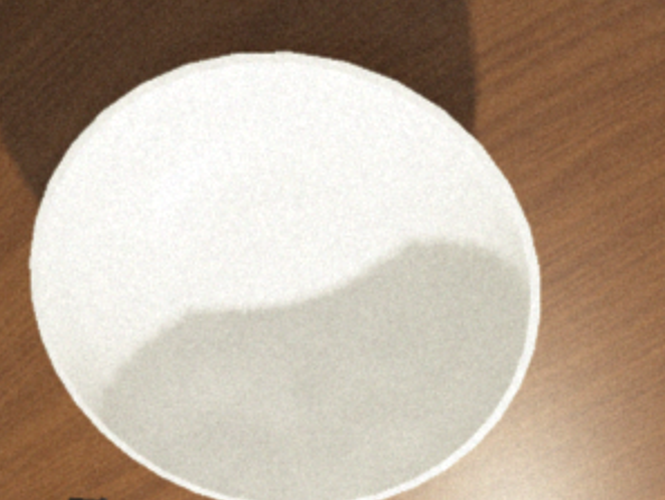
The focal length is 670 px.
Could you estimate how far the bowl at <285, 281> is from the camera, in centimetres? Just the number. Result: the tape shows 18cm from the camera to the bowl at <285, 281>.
18
